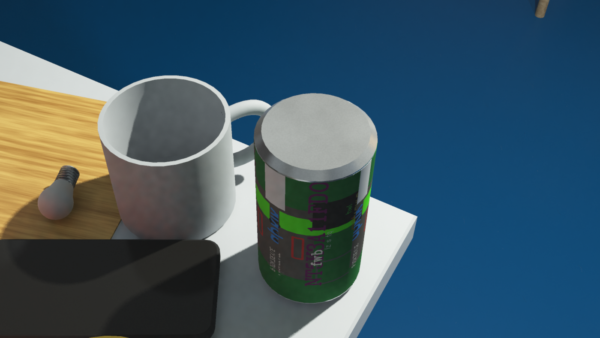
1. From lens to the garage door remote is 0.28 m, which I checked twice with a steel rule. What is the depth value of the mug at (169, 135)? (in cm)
51.3 centimetres
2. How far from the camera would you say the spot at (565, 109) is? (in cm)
185.9 centimetres
